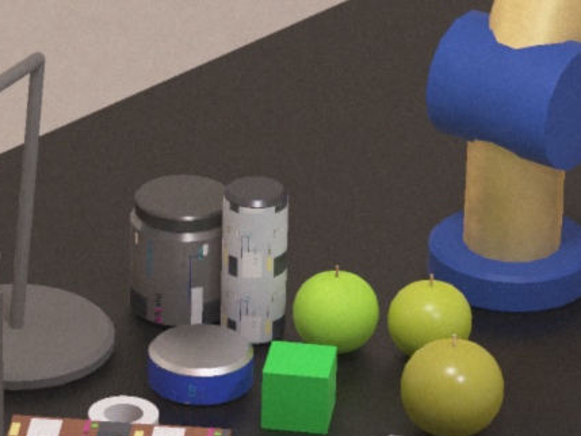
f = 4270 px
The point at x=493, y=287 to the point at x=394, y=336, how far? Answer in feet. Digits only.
0.4

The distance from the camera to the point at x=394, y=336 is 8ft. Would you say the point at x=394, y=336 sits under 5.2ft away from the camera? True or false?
False.

